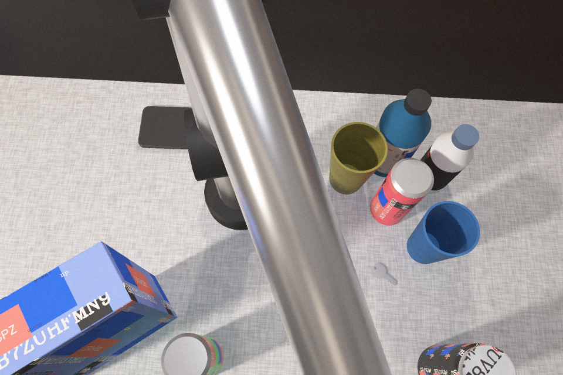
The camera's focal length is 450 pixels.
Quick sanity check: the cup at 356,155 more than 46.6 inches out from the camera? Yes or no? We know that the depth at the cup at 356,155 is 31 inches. No.
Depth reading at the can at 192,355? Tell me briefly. The depth is 22 inches.
